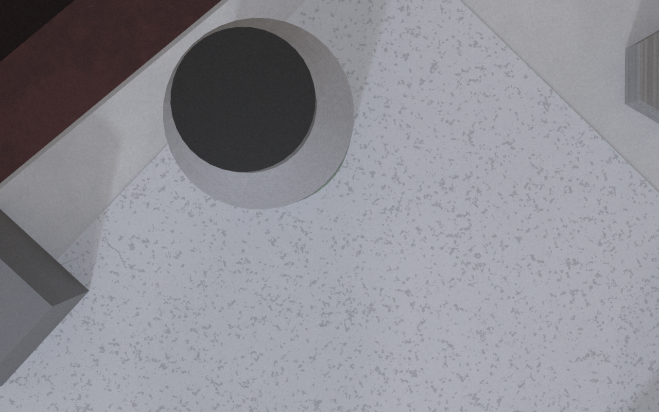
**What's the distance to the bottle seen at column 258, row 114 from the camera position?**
Roughly 20 cm.

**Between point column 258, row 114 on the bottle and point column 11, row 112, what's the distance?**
Estimated: 102 cm.

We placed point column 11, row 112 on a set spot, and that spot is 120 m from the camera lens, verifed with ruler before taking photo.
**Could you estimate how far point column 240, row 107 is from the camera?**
It's roughly 20 cm from the lens.

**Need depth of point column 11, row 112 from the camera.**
120 m can't be right. It looks like about 116 cm.

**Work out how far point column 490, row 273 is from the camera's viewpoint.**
I'd estimate 34 cm.

